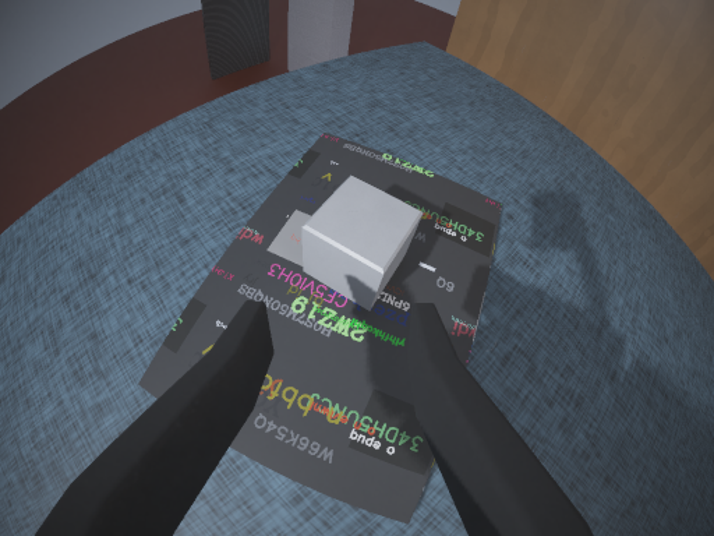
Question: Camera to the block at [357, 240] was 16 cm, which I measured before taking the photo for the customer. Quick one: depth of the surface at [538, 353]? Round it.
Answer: about 20 cm

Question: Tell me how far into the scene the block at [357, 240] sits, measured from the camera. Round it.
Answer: 16 cm

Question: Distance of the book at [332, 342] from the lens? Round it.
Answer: about 18 cm

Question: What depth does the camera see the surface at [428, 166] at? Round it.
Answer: about 29 cm

